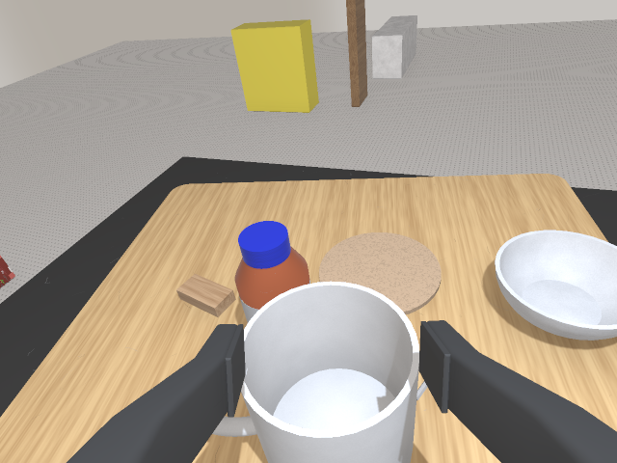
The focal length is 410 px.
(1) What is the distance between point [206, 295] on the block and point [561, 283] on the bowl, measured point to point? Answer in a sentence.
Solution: Taking depth into account, point [206, 295] on the block and point [561, 283] on the bowl are 27.4 centimeters apart.
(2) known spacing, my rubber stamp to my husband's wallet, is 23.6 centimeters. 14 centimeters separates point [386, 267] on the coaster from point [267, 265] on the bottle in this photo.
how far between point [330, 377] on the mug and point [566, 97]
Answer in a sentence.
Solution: The Euclidean distance from point [330, 377] on the mug to point [566, 97] measures 273.5 centimeters.
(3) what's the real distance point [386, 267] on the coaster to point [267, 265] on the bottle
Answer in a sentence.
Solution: The Euclidean distance from point [386, 267] on the coaster to point [267, 265] on the bottle measures 14 centimeters.
